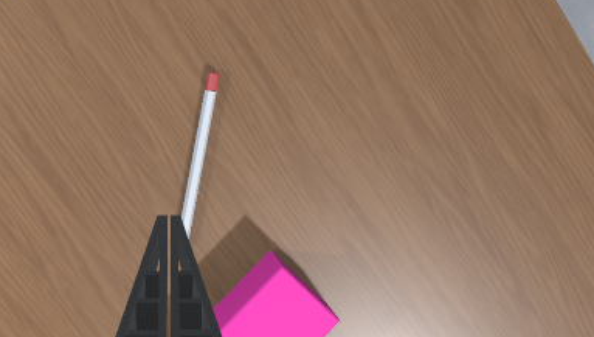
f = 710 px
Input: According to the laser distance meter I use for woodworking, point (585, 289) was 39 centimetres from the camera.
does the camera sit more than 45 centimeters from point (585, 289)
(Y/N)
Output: N
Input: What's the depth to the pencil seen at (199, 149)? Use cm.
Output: 32.4 centimeters
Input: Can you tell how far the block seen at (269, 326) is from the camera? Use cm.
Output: 32.5 centimeters
